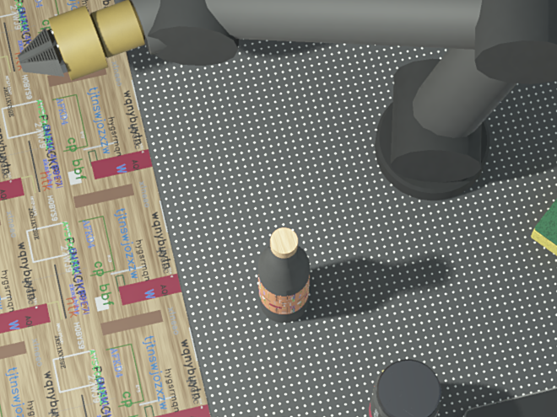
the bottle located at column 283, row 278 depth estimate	6.4 ft
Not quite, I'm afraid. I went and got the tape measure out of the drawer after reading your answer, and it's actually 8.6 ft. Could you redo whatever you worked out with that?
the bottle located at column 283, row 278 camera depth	8.6 ft
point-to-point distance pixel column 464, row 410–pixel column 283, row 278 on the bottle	1.3 ft
